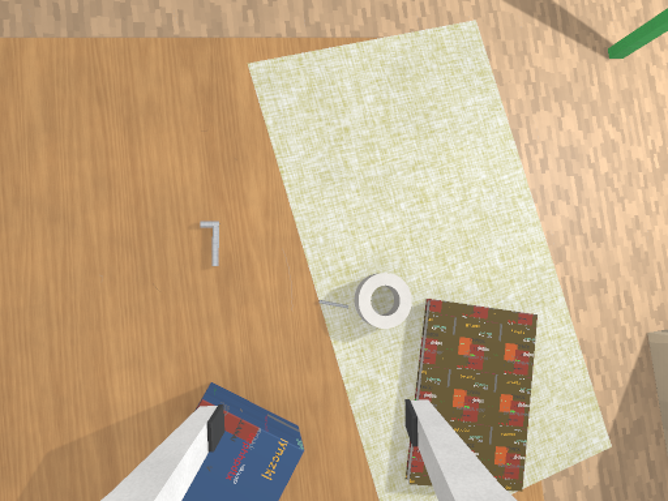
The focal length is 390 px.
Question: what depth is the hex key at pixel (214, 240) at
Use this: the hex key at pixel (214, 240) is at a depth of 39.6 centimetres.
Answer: 39.6 centimetres.

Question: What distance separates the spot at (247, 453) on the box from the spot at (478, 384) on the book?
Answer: Approximately 25.2 centimetres.

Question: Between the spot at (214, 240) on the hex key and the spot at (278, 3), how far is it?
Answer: Approximately 111.6 centimetres.

